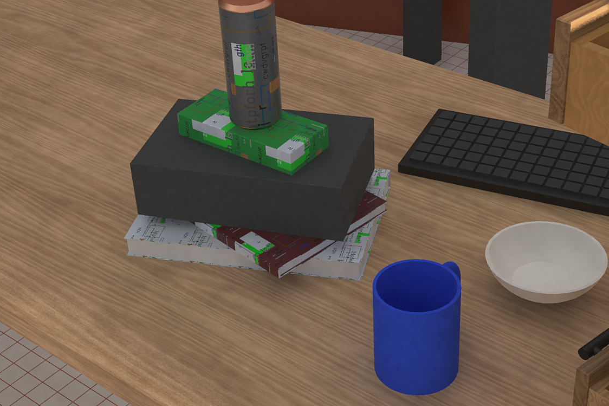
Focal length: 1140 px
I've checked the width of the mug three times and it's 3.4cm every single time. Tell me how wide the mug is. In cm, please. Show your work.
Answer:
Real size ≈ 3.4 cm (your figure)
Answer: 3.4 cm
